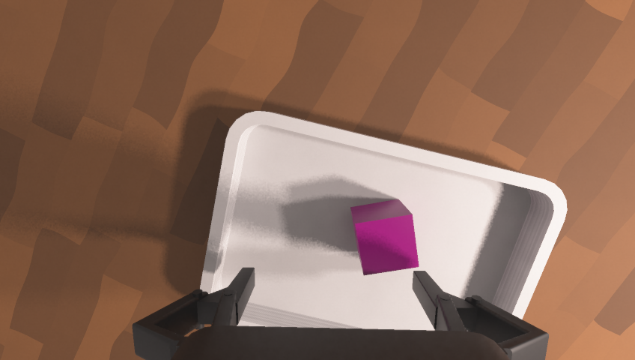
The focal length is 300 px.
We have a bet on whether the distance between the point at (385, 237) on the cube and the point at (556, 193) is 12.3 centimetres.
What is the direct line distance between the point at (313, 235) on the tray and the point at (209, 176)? 7.7 centimetres
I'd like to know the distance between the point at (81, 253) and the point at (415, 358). 22.5 centimetres
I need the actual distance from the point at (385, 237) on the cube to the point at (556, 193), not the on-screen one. 10 centimetres
